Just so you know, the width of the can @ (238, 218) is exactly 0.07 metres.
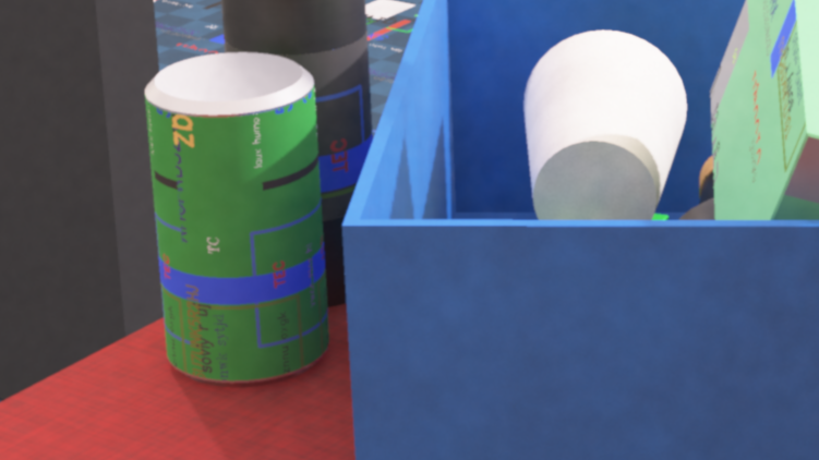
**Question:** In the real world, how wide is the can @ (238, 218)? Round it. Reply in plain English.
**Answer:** 0.07 metres wide.

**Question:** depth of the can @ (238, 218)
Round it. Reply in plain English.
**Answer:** That's 1.09 metres.

